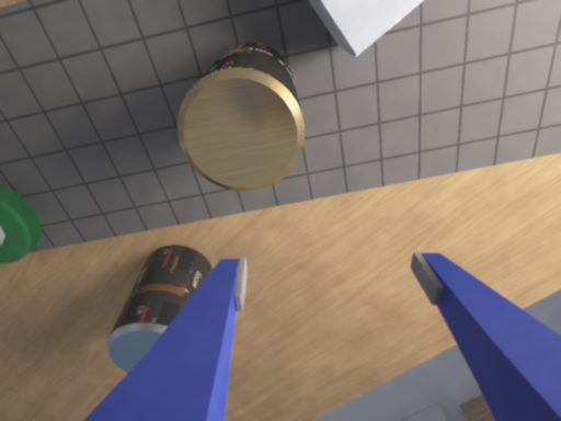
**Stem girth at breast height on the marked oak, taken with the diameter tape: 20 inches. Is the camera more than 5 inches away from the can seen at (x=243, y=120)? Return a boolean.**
true

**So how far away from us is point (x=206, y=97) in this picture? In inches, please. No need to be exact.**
6 inches

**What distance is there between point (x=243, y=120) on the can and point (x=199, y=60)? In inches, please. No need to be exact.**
5 inches

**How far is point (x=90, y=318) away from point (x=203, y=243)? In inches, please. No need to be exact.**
8 inches

